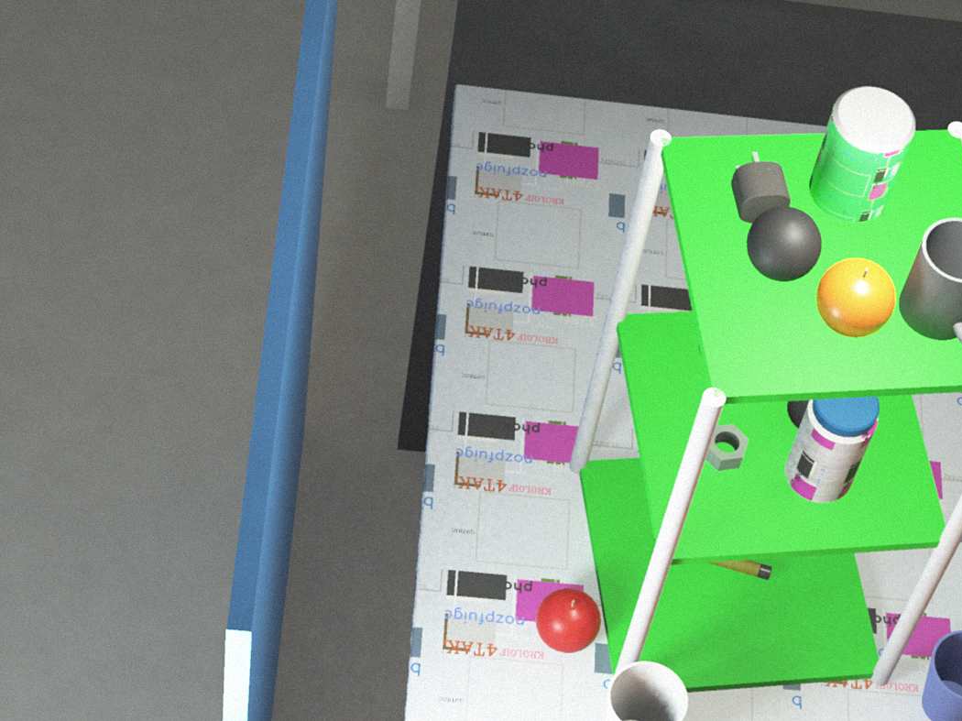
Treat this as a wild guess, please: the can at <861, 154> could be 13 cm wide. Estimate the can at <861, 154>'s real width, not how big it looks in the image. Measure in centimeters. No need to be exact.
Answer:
7 cm
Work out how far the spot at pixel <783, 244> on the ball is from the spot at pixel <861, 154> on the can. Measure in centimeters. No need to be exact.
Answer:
11 cm
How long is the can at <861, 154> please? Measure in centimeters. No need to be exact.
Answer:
13 cm
